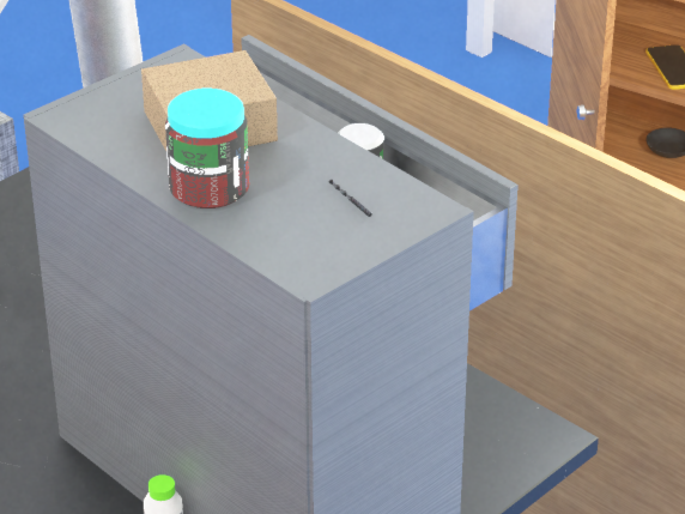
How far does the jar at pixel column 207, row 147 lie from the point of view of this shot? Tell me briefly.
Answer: Approximately 2.06 m.
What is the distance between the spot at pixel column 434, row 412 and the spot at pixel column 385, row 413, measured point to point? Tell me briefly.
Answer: Around 0.09 m, point to point.
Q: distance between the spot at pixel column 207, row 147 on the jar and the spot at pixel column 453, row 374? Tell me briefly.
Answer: Around 0.38 m.
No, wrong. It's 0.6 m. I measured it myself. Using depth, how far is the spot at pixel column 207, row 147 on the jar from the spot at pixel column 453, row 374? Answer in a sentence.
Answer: You said it's 0.6 m.
